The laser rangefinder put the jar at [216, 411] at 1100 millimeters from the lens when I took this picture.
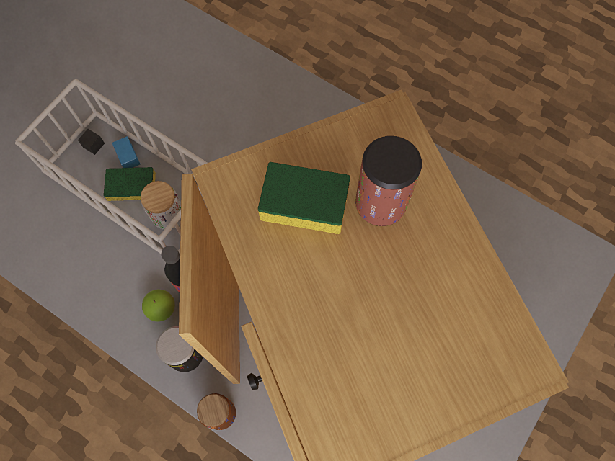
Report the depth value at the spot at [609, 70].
2414 millimeters.
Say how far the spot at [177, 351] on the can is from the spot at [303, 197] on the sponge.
532 millimeters.
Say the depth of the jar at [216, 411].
1100 millimeters.
